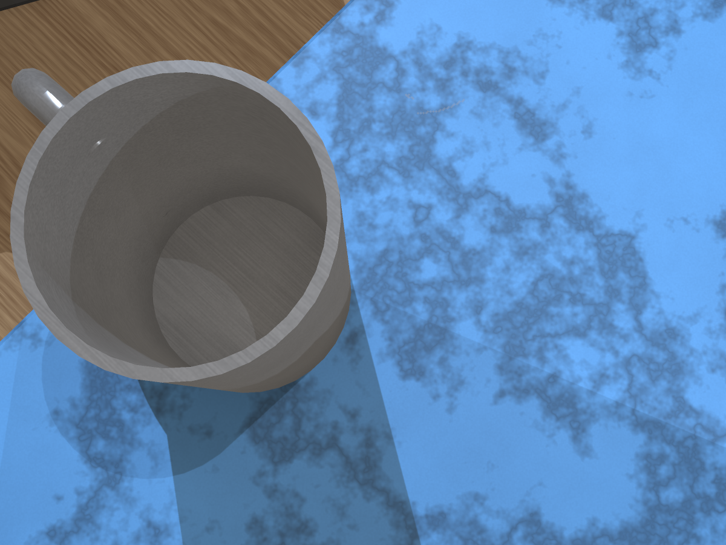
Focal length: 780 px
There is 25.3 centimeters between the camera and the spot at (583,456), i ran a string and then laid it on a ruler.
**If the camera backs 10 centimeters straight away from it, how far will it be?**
35.3 centimeters.

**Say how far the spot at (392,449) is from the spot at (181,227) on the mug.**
10.1 centimeters.

